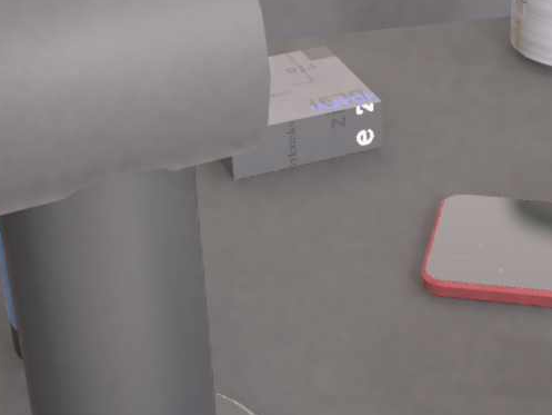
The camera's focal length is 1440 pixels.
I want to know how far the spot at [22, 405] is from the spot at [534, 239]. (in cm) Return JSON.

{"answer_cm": 23.2}

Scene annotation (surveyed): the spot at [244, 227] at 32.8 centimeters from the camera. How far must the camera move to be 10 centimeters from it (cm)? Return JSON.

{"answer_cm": 22.8}

